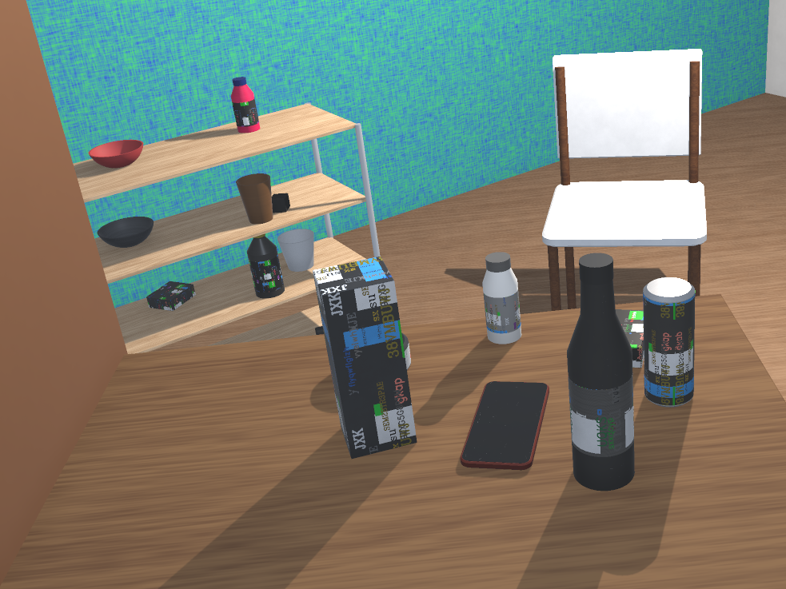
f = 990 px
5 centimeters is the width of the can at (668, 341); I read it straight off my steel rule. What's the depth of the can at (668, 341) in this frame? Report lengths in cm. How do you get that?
Real span = 5.0 cm, as given
Edges: (644, 342), (694, 342)
Span in pixels = 694 - 644 = 50 px
Depth = focal length * real span / span in pixels = 990 * 5.0 / 50 = 99.0 cm
